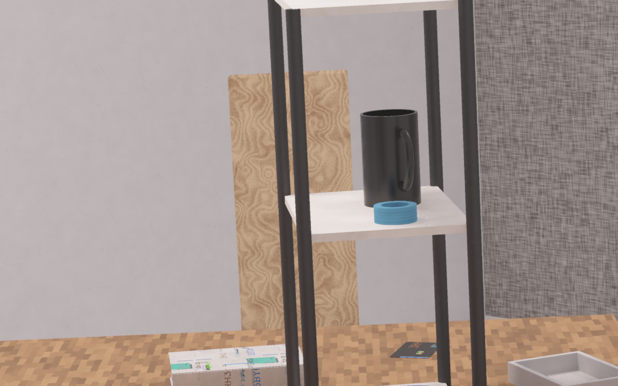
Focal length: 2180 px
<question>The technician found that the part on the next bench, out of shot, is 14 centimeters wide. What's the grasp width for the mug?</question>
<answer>Approx. 7 centimeters</answer>
